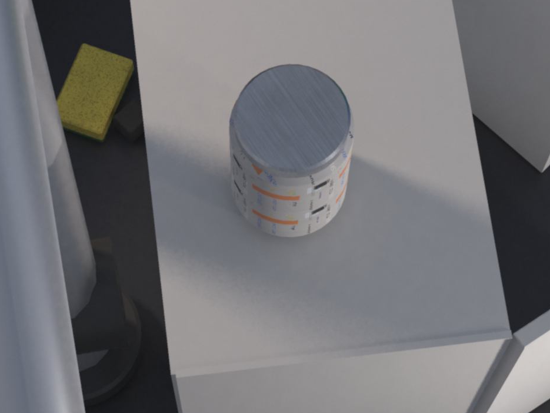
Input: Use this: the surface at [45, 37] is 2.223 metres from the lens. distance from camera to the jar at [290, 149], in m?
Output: 1.434 metres
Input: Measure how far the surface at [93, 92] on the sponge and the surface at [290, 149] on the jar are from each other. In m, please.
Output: 0.774 metres
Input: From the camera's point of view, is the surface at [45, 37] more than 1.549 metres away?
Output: yes
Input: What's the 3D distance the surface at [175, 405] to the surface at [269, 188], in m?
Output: 0.66 metres
